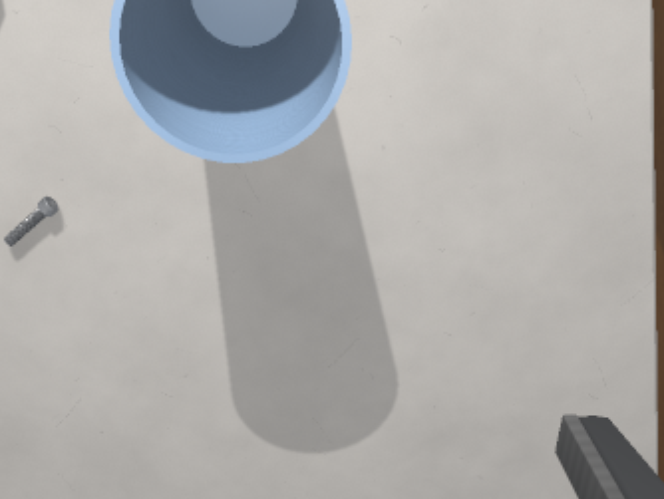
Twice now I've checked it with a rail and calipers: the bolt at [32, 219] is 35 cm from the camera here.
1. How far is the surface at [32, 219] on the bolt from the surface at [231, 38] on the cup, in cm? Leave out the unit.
12.4
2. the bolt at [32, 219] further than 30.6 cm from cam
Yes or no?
Yes
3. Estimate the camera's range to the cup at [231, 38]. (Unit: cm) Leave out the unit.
32.3
